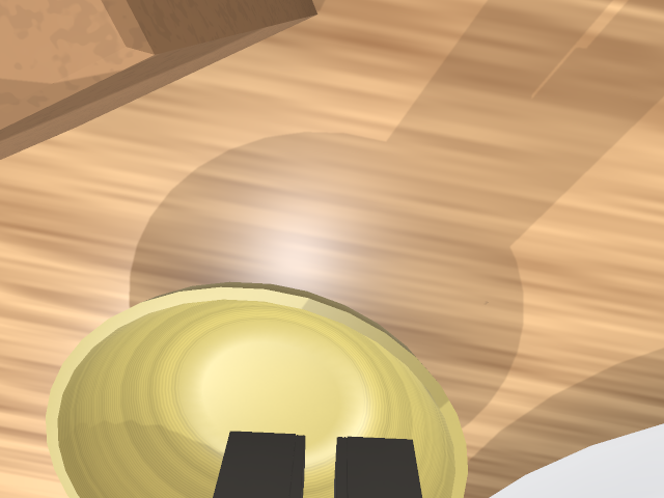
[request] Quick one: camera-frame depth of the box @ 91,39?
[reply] Somewhere near 25 millimetres.
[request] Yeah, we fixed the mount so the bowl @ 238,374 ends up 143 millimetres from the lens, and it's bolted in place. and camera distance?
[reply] Depth: 143 millimetres.
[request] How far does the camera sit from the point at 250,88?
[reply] Depth: 114 millimetres.
